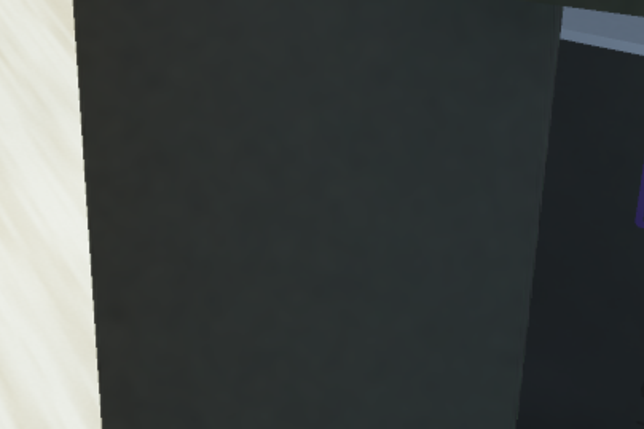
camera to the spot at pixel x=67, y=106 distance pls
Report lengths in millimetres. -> roughly 347 millimetres
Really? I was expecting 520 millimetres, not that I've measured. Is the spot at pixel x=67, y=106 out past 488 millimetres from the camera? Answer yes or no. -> no
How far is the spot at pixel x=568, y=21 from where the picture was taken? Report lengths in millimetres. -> roughly 188 millimetres
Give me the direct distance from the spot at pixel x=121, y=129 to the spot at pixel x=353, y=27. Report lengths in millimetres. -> roughly 24 millimetres
